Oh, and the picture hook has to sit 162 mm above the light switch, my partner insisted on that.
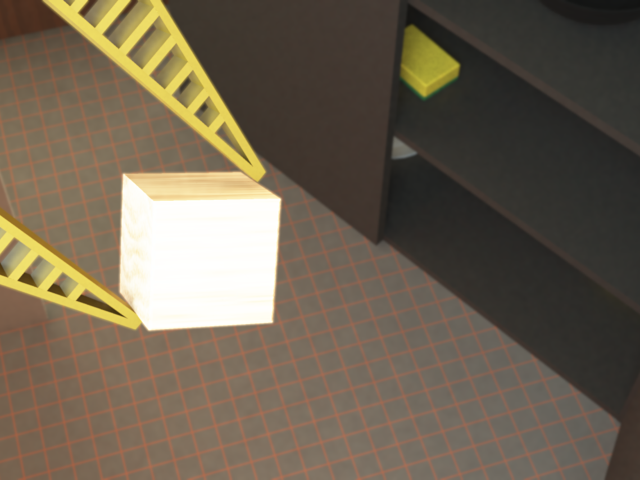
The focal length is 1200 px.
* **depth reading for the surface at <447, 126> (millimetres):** 1420
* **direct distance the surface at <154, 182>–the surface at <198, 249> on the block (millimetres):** 27
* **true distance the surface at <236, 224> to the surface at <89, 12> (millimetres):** 68
